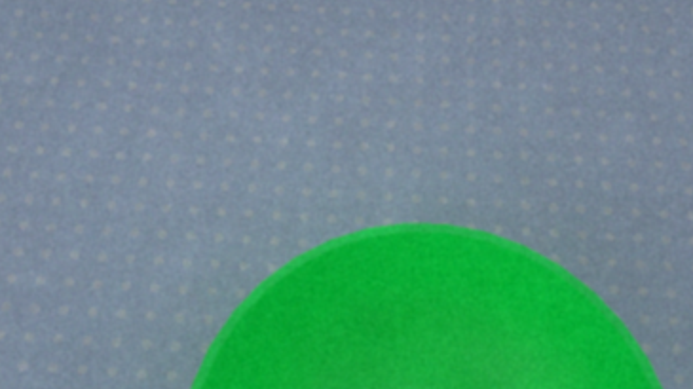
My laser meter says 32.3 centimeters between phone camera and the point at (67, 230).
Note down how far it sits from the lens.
It's 32.3 centimeters.

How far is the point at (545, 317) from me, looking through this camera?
27.8 centimeters from the camera.

